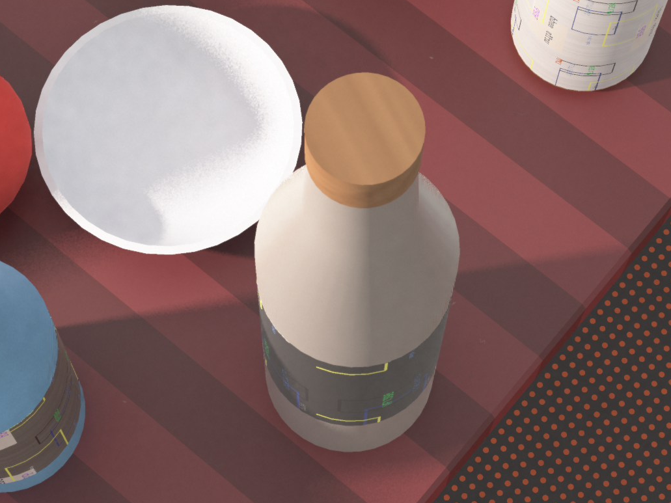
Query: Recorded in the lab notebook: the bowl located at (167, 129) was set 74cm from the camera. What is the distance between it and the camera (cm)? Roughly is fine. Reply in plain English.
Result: I'll go with the given 74cm.
